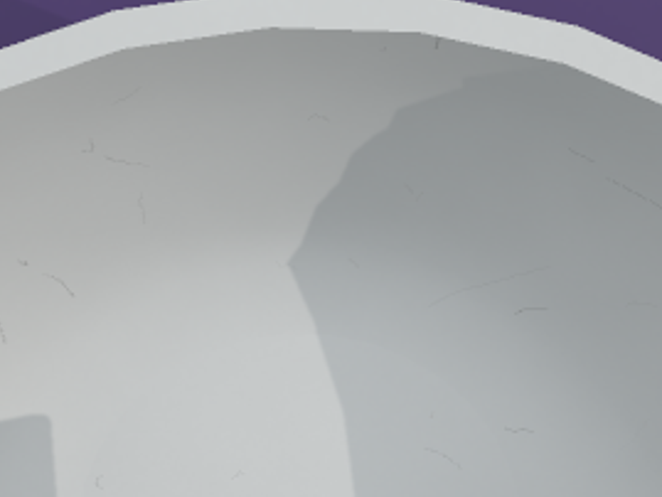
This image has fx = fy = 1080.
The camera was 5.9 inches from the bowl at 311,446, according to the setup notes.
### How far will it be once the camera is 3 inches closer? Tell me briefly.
That would be 2.9 inches.

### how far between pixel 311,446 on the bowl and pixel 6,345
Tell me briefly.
From pixel 311,446 on the bowl to pixel 6,345 it is 1.7 inches.

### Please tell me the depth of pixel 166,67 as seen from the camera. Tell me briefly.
Pixel 166,67 sits 4 inches from the camera.

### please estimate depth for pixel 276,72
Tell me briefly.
The distance from the camera to pixel 276,72 is 4.2 inches.

